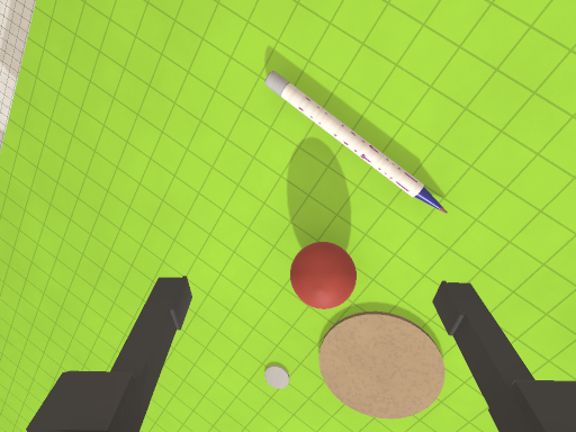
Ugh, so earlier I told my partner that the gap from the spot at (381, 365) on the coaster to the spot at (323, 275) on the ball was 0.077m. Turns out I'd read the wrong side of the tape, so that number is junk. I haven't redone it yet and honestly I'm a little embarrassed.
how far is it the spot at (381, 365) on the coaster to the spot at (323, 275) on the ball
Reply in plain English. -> The straight-line distance between the spot at (381, 365) on the coaster and the spot at (323, 275) on the ball is 0.101m.
